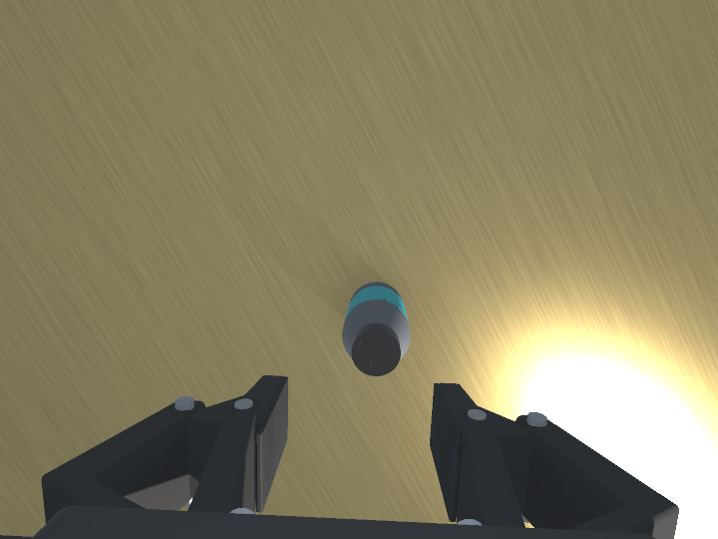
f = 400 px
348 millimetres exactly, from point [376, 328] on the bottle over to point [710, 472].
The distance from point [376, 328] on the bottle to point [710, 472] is 348 millimetres.
